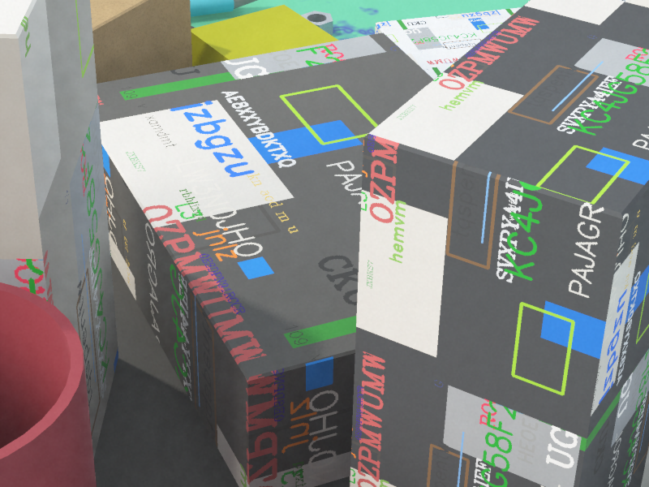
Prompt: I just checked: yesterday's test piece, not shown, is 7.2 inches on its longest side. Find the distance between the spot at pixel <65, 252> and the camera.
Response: approximately 16.2 inches

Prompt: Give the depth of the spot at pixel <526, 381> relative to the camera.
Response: approximately 12.6 inches

